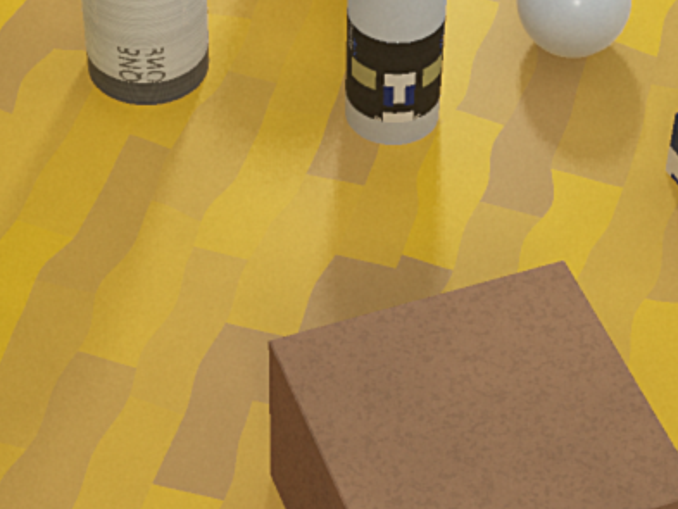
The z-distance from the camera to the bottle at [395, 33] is 102 cm.
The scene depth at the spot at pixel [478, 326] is 87.9 cm.
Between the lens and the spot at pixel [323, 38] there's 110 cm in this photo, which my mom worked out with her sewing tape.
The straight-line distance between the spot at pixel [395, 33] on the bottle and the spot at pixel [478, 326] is 18.9 cm.
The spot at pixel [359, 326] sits 86 cm from the camera.
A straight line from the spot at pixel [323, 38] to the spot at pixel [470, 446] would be 33.4 cm long.
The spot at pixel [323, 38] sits 110 cm from the camera.
